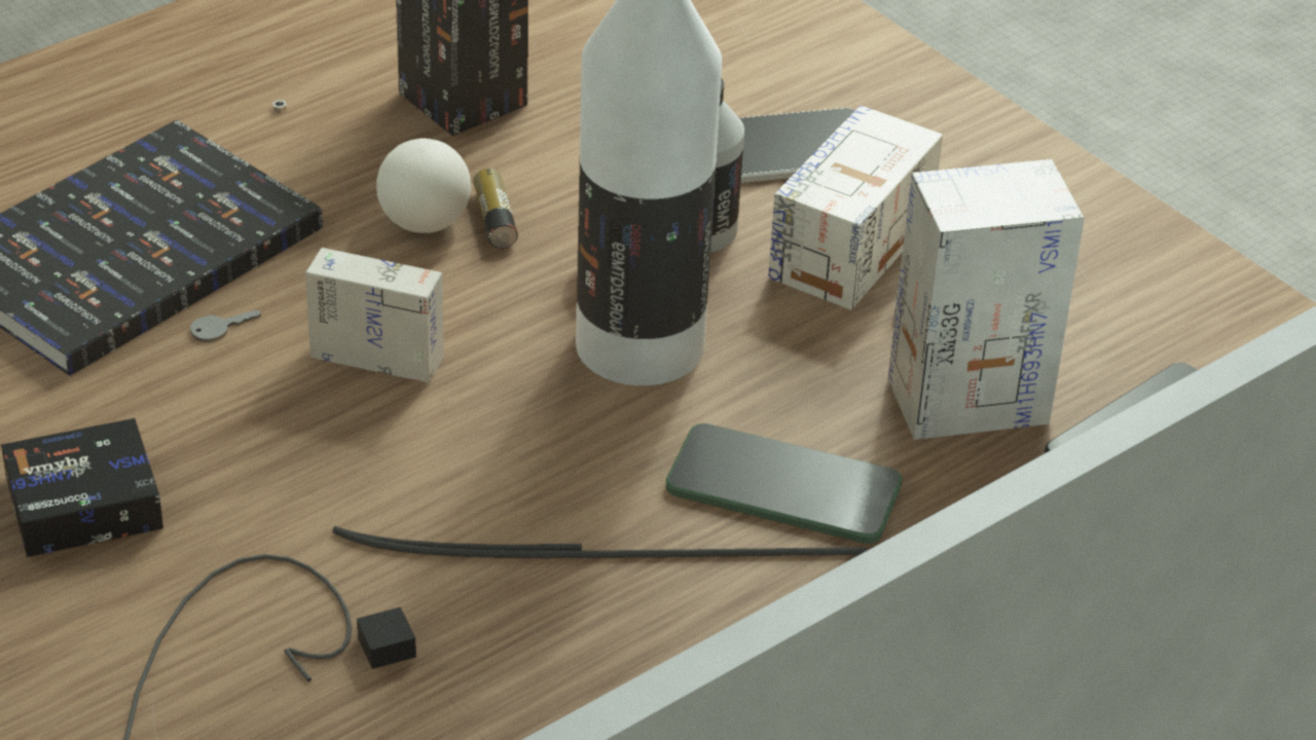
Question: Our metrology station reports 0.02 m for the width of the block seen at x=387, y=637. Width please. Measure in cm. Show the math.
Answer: Real size = 2.0 cm (your figure)
Answer: 2.0 cm
